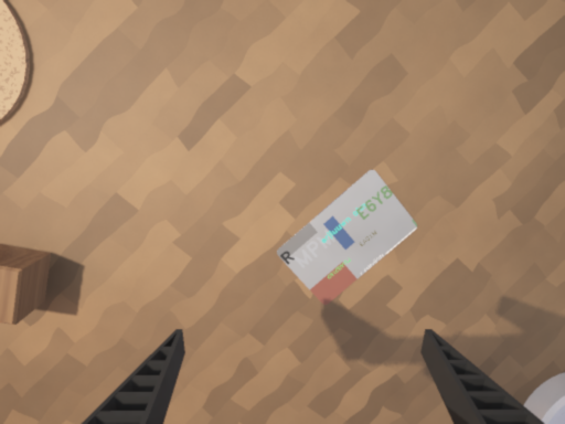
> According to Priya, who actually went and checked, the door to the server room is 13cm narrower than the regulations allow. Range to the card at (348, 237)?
approximately 24.7cm
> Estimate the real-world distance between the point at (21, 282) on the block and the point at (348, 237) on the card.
approximately 19.5cm
